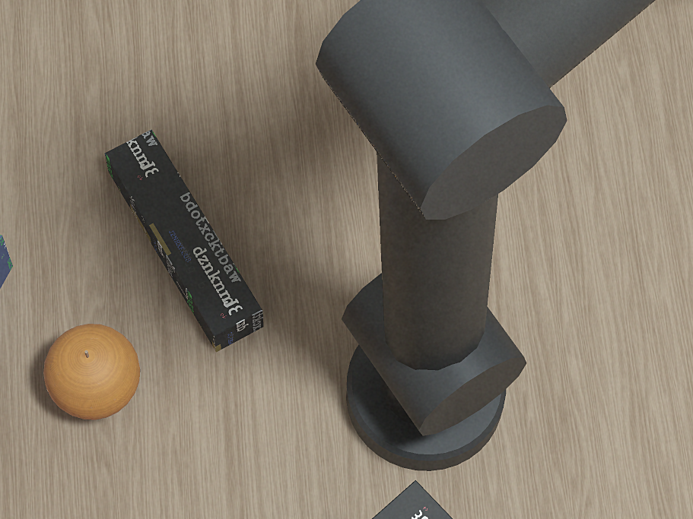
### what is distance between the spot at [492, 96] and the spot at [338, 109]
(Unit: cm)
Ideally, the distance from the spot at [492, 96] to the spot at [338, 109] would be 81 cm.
around 67.9 cm

